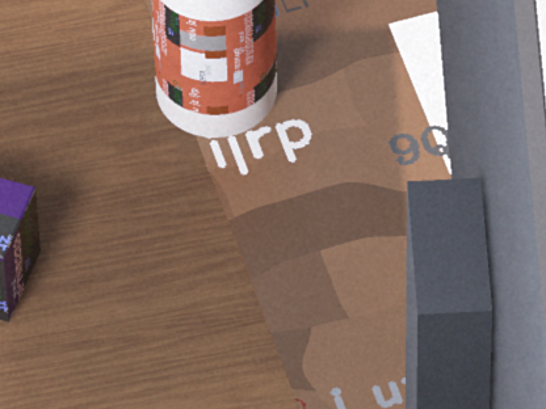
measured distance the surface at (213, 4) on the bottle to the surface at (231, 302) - 12 cm
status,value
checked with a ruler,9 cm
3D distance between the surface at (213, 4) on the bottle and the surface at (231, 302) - 9 cm
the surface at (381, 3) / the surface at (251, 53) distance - 7 cm
